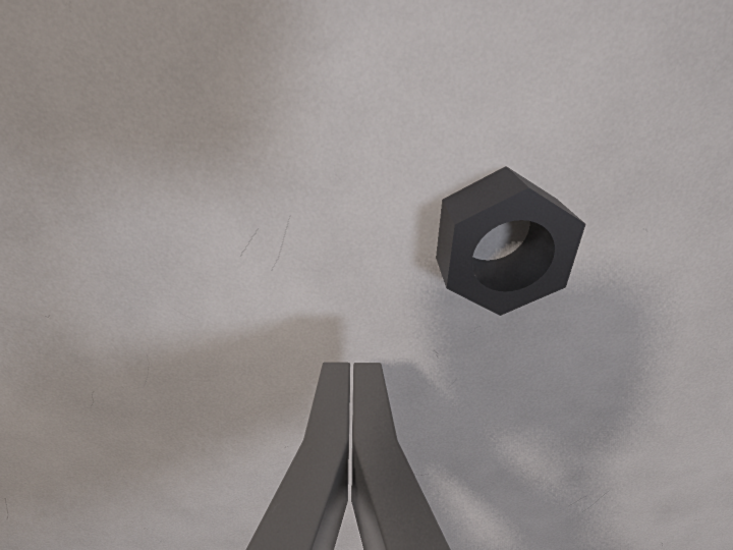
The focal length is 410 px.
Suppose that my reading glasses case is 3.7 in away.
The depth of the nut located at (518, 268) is 3.6 in.
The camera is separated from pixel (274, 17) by 2.8 in.
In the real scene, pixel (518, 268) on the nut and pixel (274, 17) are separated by 2.8 in, point to point.
